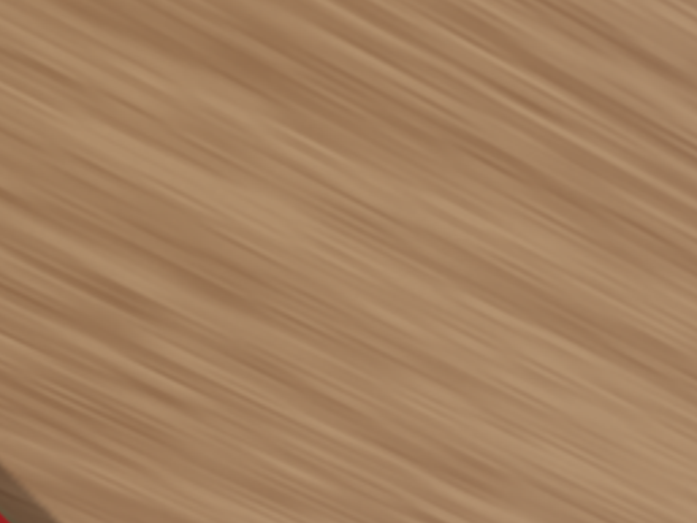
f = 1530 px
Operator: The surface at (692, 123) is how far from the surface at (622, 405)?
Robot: 32 millimetres
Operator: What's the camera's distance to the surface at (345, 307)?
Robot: 159 millimetres
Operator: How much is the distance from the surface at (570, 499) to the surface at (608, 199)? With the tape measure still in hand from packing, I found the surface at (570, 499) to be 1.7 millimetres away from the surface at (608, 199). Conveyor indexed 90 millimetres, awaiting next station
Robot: It looks closer to 35 millimetres, so I'd double-check that 1.7 millimetres.
